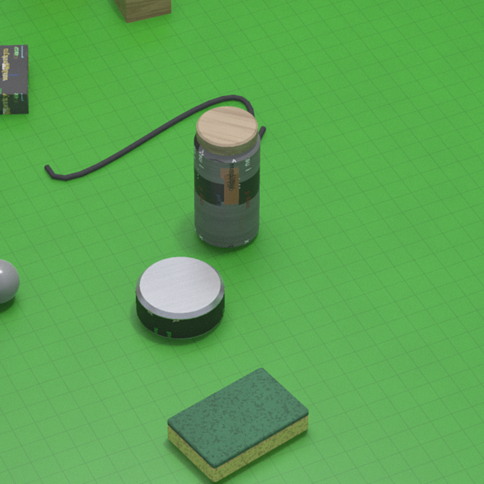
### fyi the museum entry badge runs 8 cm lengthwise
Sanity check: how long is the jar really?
I'd put the jar at 14 cm.

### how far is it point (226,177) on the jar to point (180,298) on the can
Straight line: 13 cm.

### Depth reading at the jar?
261 cm, roughly.

